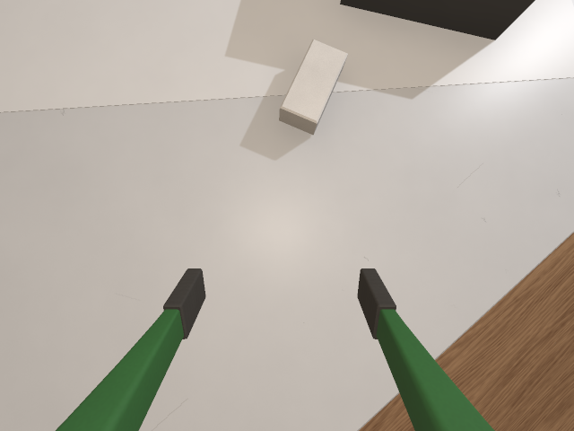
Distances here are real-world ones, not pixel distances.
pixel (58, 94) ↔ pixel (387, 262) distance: 28.2 cm.
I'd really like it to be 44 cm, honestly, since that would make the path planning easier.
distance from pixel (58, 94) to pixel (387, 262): 28.2 cm.
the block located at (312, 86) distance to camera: 19.5 cm.
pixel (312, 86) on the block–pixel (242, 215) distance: 10.9 cm.
